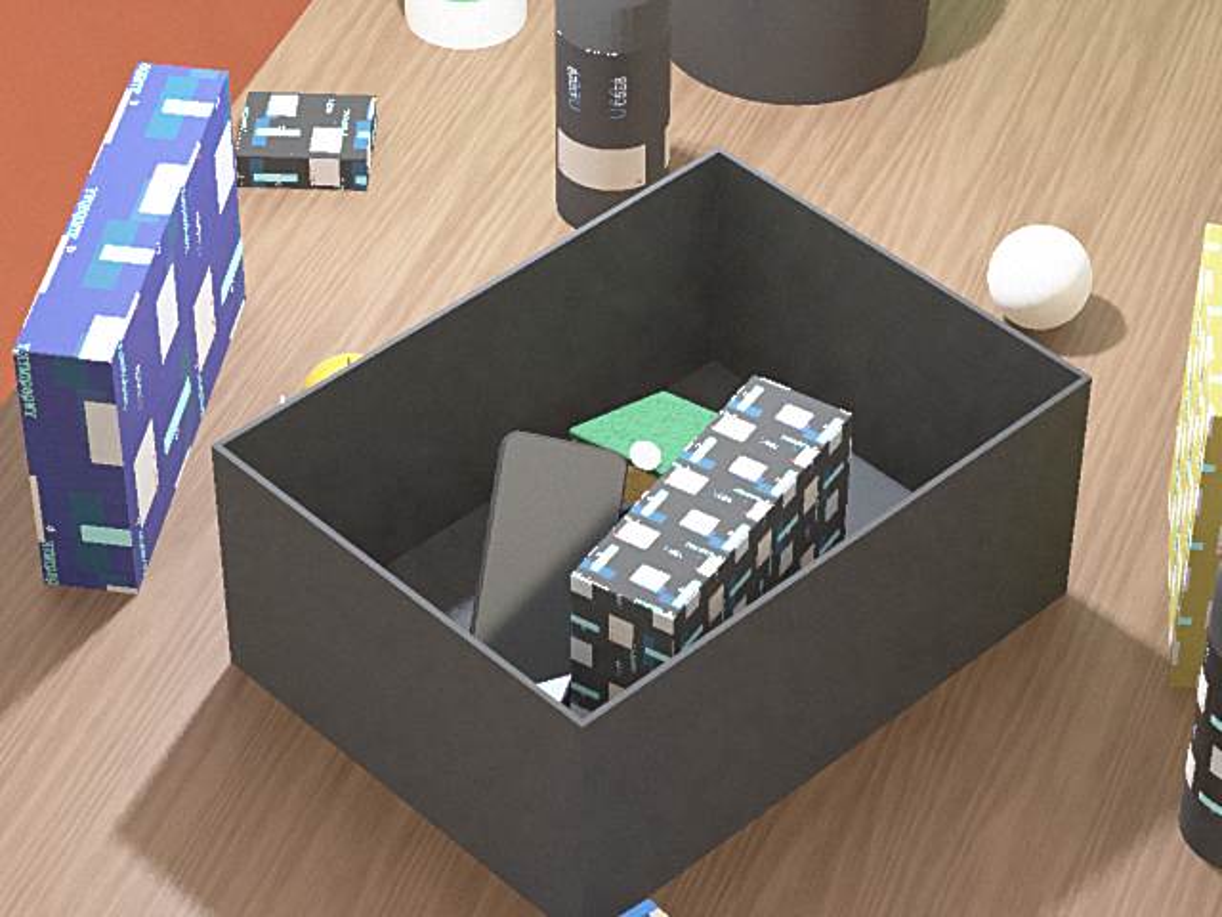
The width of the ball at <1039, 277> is 0.06 m.
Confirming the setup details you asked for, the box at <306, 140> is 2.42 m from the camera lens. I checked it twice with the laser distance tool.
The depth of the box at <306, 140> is 2.42 m.
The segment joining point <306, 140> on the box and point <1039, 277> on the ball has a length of 0.49 m.
